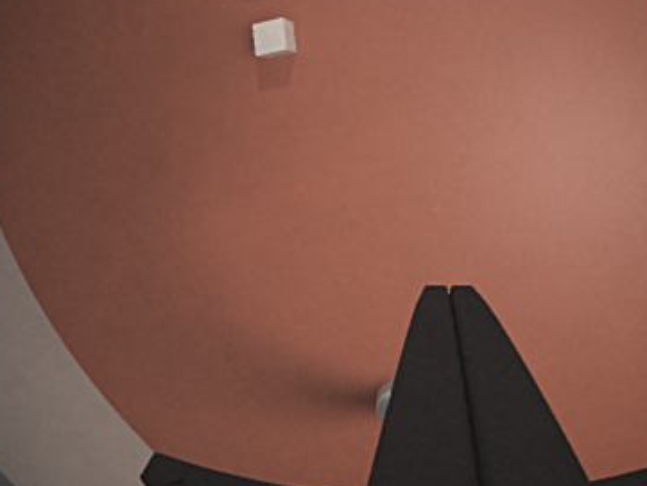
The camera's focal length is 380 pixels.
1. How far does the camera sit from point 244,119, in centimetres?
34.9 cm.
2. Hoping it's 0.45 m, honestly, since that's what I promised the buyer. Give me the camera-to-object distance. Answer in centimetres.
34.9 cm.
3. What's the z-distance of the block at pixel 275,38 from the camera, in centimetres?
28.6 cm.
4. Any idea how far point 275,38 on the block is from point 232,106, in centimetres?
8.6 cm.
